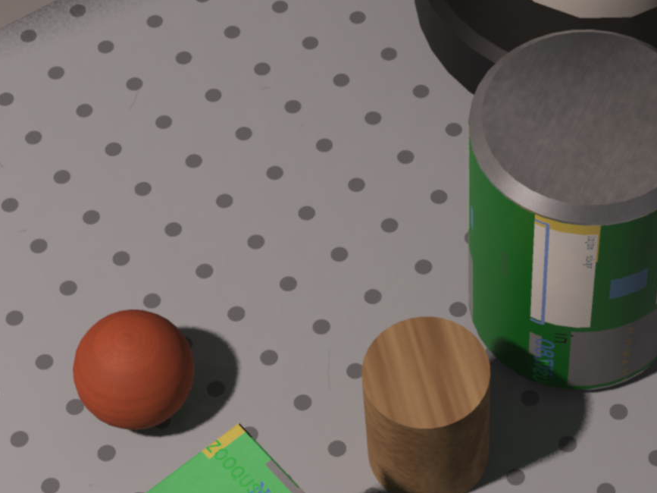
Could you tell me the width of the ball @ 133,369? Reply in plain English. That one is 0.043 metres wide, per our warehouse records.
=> It's 0.043 metres, as stated.
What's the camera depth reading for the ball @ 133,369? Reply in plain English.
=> Depth: 0.793 metres.
